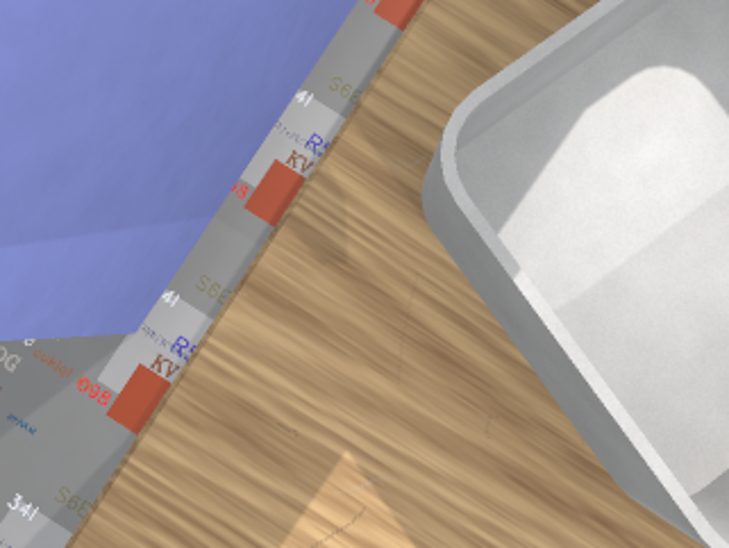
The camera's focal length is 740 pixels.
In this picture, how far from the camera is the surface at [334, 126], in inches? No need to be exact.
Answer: Approximately 45 inches
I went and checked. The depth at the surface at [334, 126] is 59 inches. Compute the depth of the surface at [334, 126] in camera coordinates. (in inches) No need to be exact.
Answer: 59 inches
